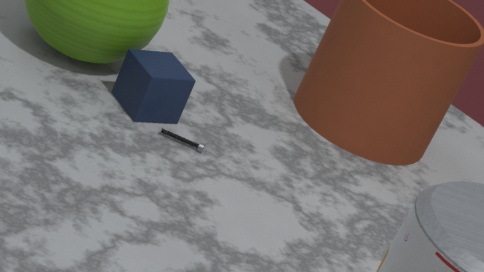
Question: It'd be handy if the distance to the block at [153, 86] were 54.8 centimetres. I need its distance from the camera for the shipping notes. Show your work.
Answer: Real size ≈ 3.7 cm
Opposite edges: (119, 73), (186, 100)
Size in pixels = √((186 - 119)² + (100 - 73)²) = 72 px
Focal length ≈ 1430 px
Distance from the camera = focal length × real size / size in pixels = 1430 × 3.7 / 72 = 73.5 cm
